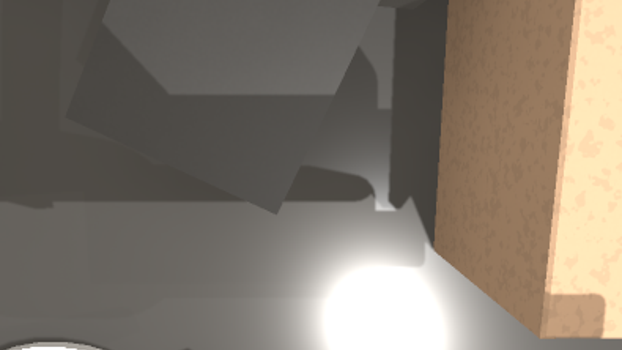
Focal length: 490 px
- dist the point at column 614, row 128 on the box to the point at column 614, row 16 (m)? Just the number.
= 0.02
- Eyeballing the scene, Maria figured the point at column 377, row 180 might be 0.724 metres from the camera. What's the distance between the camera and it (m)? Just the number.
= 0.168
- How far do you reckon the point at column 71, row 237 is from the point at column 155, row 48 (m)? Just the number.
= 0.094
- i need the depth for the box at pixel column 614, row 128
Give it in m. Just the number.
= 0.099
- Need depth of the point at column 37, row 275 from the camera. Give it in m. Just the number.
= 0.162
